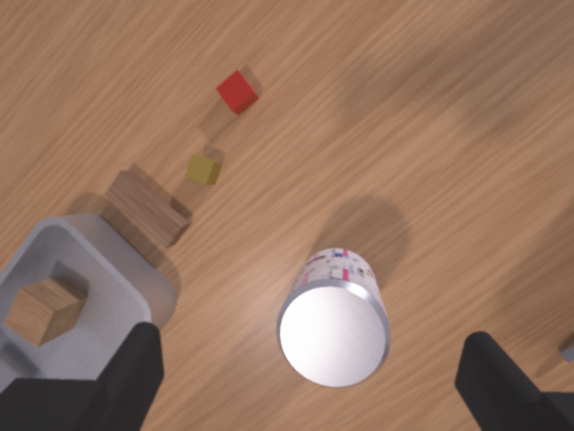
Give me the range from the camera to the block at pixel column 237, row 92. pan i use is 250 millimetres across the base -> 295 millimetres
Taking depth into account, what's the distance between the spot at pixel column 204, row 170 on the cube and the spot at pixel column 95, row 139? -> 138 millimetres
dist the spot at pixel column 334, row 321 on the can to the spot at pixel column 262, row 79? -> 228 millimetres
